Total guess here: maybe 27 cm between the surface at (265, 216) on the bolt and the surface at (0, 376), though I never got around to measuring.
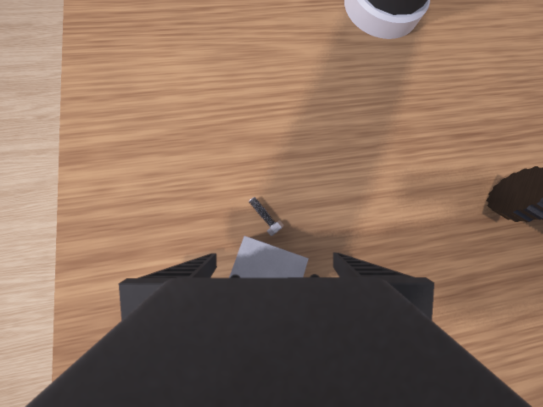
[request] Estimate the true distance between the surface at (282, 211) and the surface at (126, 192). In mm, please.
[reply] Approximately 136 mm
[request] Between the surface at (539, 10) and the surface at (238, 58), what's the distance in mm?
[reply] Approximately 389 mm
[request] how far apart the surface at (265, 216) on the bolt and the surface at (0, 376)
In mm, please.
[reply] Approximately 1251 mm
